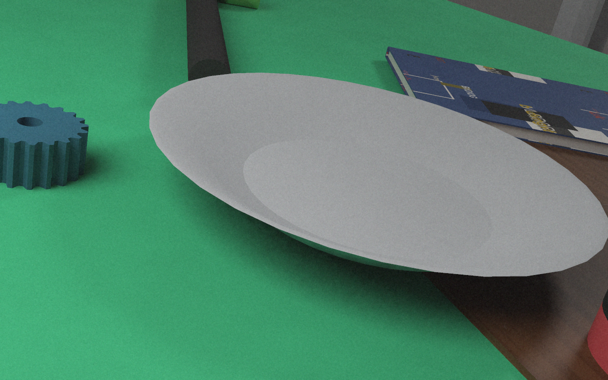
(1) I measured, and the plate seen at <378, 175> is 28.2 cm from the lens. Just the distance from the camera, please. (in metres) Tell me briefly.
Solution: Depth: 0.282 m.
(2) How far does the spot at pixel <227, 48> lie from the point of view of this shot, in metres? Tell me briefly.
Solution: The camera is 0.419 m from the spot at pixel <227, 48>.
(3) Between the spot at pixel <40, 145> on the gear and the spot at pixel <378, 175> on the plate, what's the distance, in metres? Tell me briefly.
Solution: I get 0.123 m.
